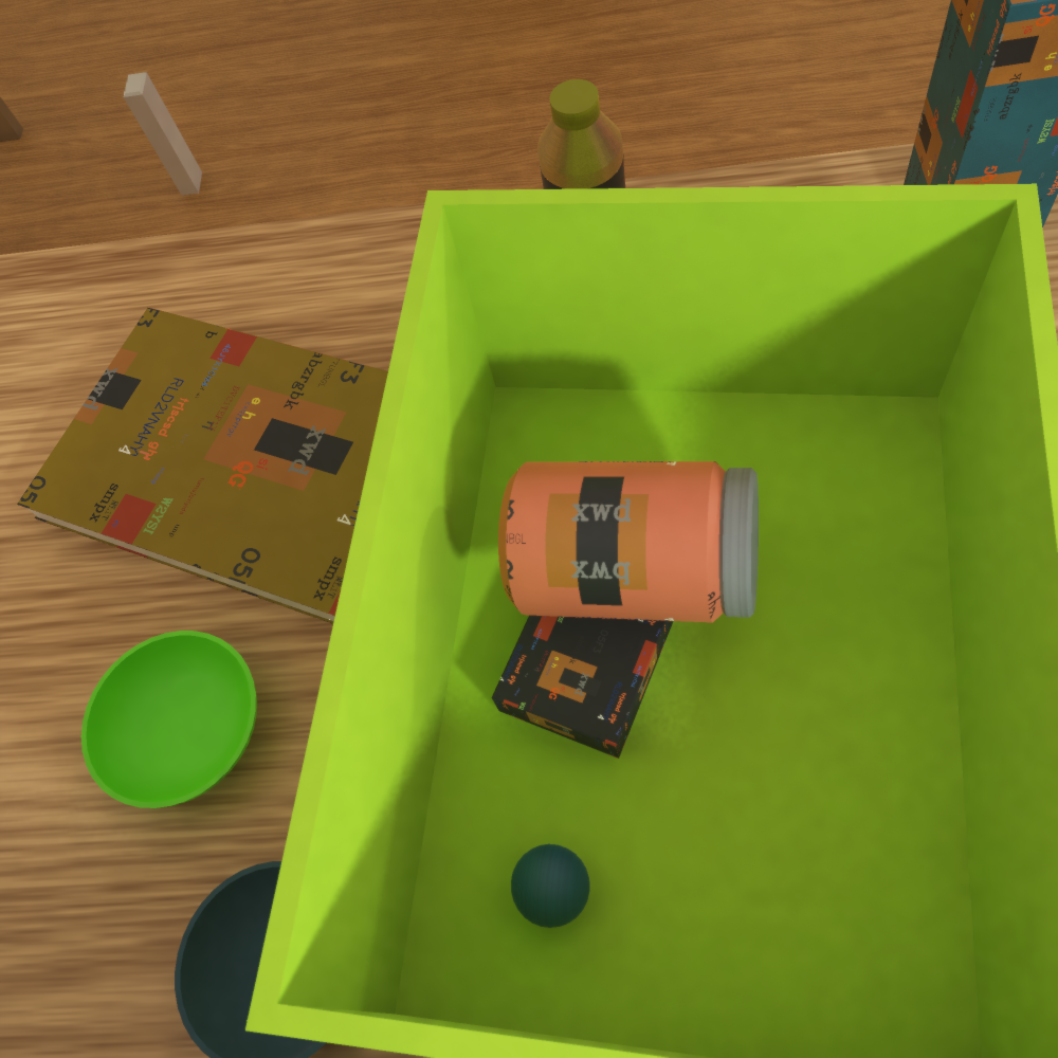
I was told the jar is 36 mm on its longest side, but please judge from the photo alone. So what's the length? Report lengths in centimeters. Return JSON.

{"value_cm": 12.5}

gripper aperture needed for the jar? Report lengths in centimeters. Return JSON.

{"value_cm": 7.8}

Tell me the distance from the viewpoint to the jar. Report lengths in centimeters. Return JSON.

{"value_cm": 48.4}

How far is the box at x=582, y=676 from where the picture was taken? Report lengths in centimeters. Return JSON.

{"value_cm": 55}

